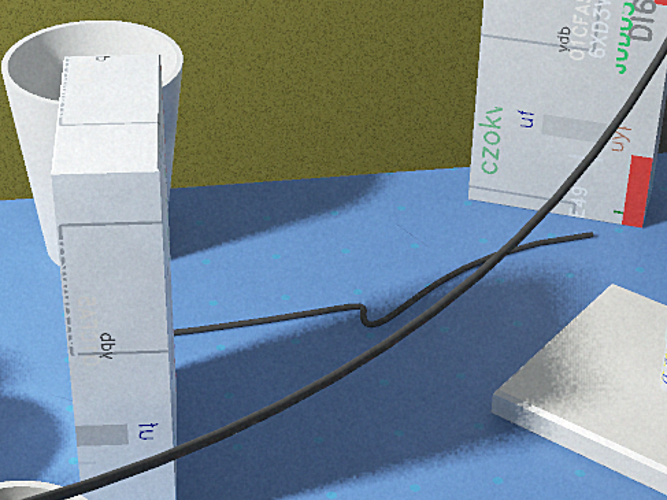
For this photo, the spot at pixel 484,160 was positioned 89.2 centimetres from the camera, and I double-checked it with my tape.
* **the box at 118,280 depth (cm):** 62.1
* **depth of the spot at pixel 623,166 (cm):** 87
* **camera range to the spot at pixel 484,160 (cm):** 89.2
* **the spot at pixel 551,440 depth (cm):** 74.2
